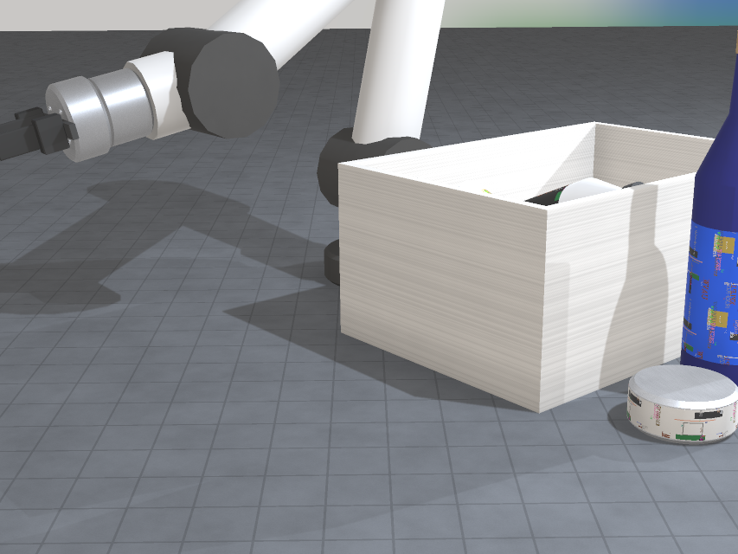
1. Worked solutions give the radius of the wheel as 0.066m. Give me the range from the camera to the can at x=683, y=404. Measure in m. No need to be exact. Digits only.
0.82
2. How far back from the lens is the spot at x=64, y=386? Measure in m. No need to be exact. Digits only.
0.95
